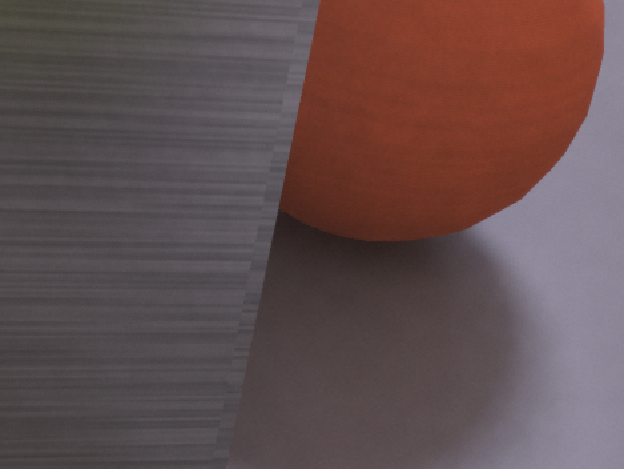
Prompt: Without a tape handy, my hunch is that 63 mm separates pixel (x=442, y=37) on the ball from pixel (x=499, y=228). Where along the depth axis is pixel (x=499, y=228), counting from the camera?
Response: about 283 mm

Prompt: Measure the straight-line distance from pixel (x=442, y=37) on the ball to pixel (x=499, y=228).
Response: about 52 mm

